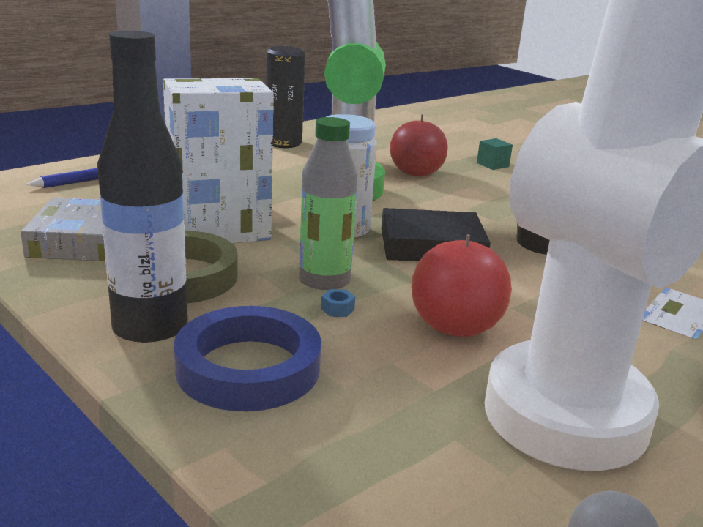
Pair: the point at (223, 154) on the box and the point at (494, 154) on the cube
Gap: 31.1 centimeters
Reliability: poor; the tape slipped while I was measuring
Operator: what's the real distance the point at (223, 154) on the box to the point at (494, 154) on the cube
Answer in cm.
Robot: 44.9
